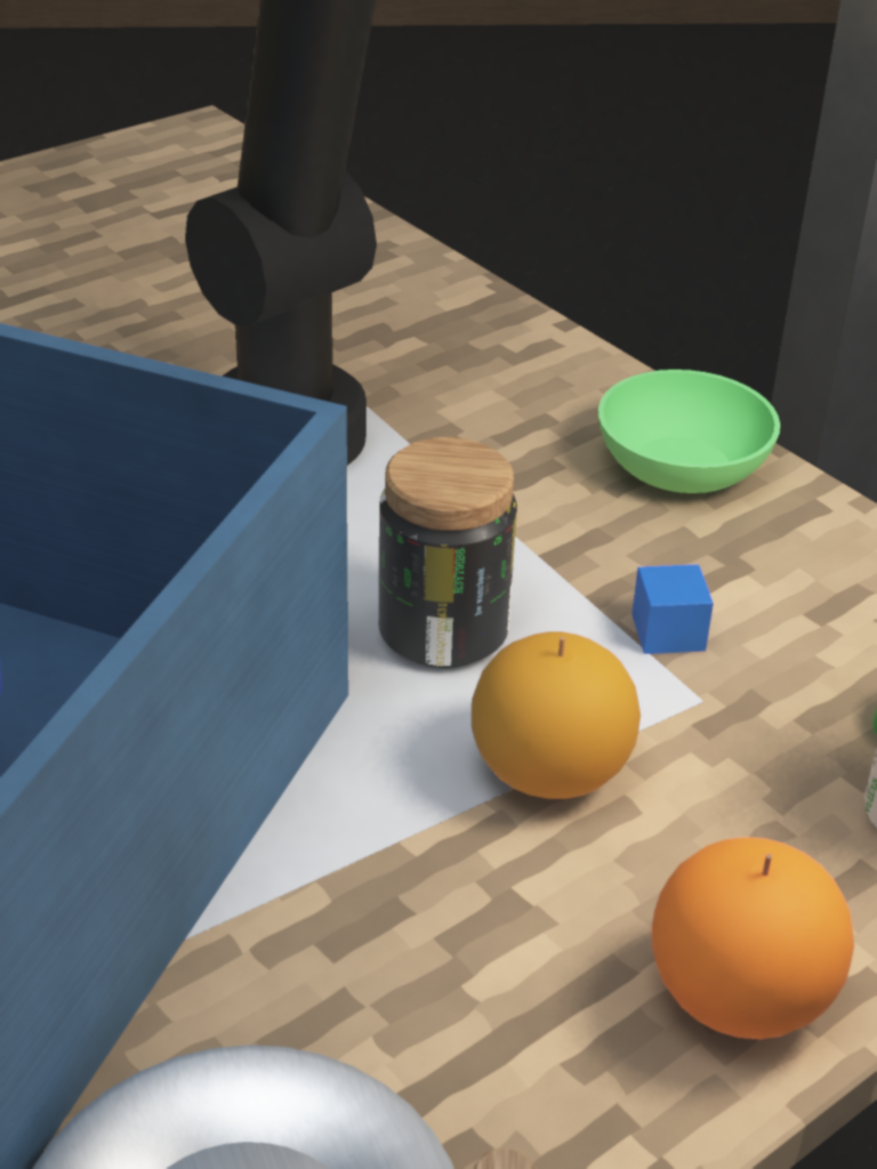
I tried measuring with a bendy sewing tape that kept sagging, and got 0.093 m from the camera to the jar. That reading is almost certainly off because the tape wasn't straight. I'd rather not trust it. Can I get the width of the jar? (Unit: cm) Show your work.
Distance ≈ 84.1 cm
Opposite edges: (380, 551), (513, 553)
Size in pixels = √((513 − 380)² + (553 − 551)²) = 133 px
Focal length ≈ 1700 px
True size = distance × size in pixels / focal length = 84.1 × 133 / 1700 = 6.6 cm
